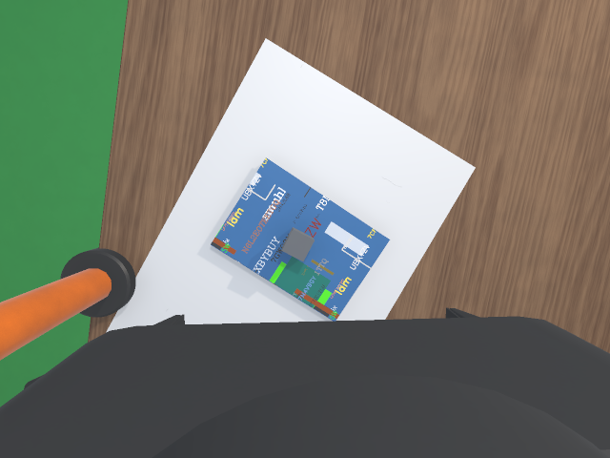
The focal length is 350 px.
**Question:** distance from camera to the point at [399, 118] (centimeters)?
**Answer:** I'd estimate 47.7 centimeters.

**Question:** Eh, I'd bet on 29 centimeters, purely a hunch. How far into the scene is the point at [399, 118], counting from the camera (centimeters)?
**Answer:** Somewhere near 47.7 centimeters.

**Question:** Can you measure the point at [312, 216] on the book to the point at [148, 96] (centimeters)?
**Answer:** That's roughly 26.6 centimeters.

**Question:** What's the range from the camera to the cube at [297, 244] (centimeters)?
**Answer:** It's 44.3 centimeters away.

